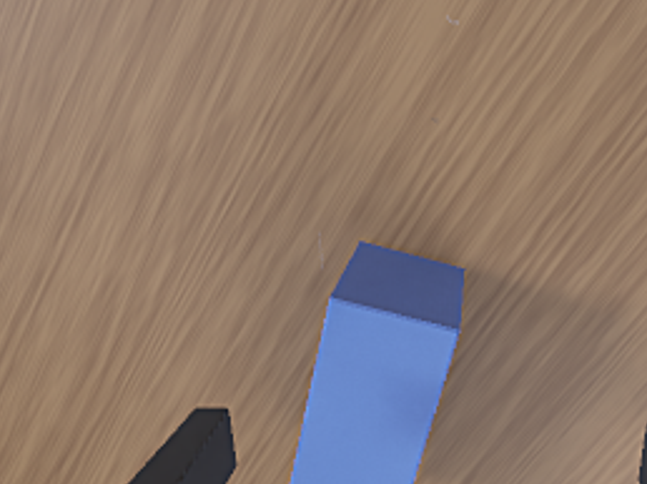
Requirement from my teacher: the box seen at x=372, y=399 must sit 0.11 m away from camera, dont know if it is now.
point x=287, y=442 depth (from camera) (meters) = 0.259
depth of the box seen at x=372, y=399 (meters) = 0.187
